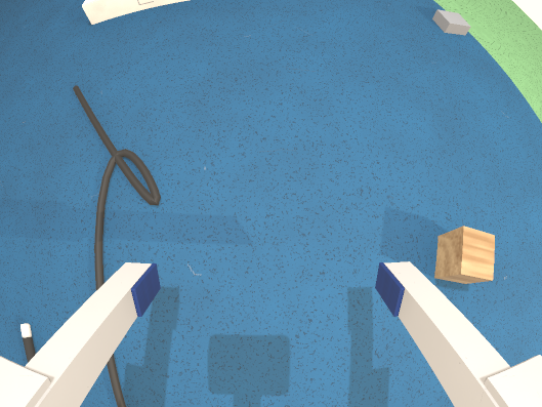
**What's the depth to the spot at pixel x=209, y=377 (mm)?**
141 mm

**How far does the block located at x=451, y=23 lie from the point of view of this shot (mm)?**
233 mm

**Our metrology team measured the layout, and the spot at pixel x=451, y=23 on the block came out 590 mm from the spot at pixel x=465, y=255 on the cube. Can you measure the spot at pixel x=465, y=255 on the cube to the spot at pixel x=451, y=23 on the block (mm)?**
590 mm

